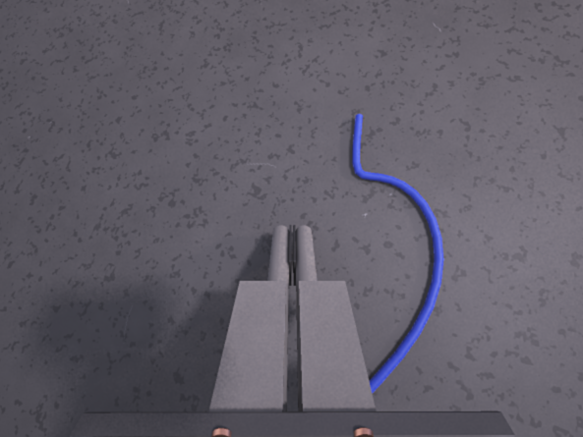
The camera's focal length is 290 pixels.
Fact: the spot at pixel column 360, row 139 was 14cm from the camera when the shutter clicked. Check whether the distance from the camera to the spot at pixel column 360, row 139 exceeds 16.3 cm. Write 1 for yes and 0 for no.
0

